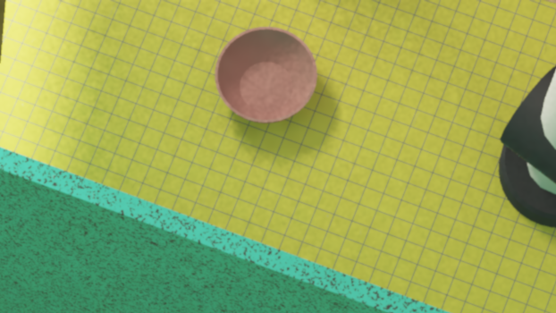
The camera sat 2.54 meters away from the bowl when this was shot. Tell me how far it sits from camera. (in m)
2.54 meters.
